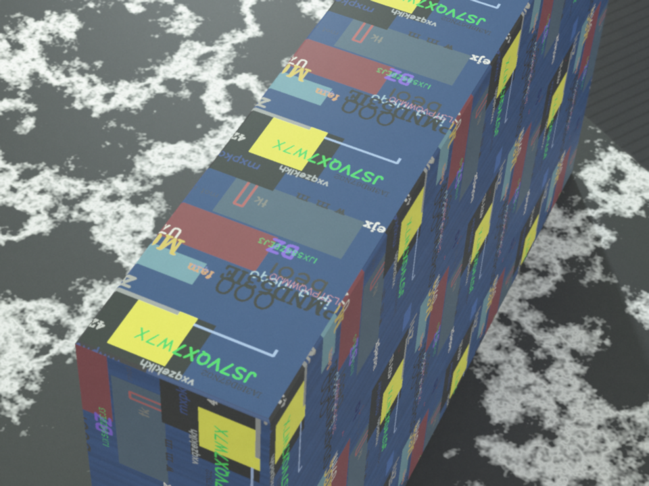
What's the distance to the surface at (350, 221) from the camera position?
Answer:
about 44 cm
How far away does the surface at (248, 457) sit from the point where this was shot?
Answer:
about 40.9 cm
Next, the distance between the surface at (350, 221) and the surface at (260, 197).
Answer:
about 2.6 cm
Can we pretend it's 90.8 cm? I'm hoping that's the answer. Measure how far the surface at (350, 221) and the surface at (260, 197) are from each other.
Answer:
about 2.6 cm
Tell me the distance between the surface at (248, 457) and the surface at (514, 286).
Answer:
about 28.2 cm
